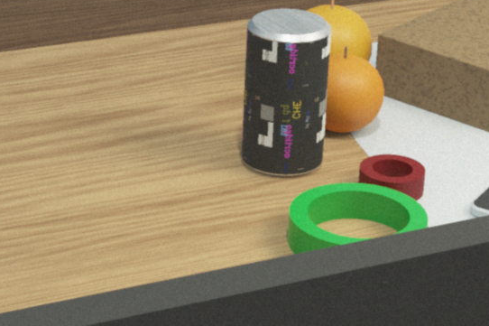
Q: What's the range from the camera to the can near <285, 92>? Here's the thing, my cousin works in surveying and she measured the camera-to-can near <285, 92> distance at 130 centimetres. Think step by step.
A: Depth = 130.0 cm, as given
So the depth is 130.0 cm.
